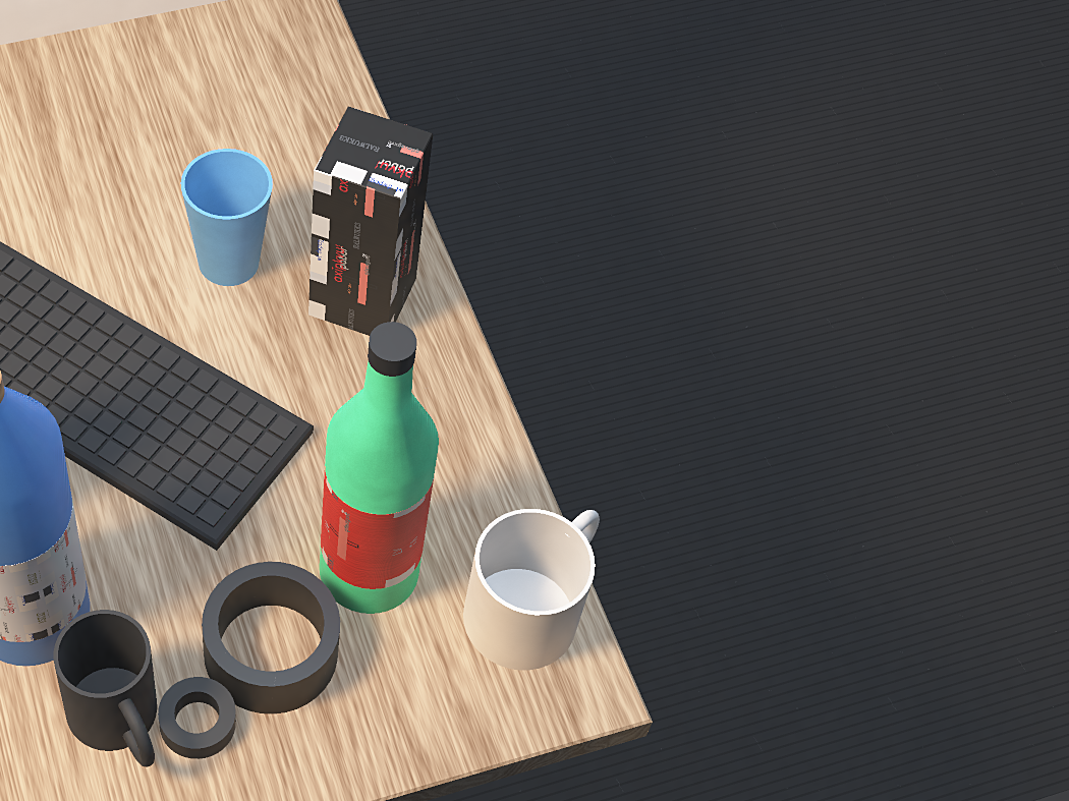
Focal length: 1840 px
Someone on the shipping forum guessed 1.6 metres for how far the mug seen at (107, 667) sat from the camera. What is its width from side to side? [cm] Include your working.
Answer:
Depth ≈ 124.6 cm
Edges: (61, 695), (153, 684)
Size in pixels = sqrt((153 - 61)^2 + (695 - 684)^2) = 93 px
Real size = depth * size in pixels / focal length = 124.6 * 93 / 1840 = 6.3 cm
